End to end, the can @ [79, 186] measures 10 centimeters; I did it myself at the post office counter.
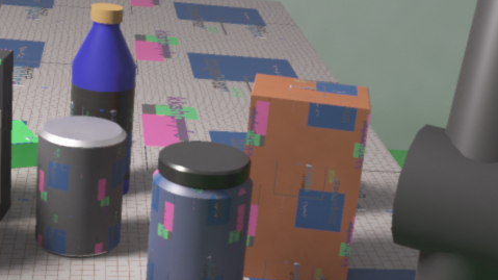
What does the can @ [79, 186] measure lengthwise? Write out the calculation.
Physical size = 10.0 cm, as given
There's nothing to calculate: the length is 10.0 cm.
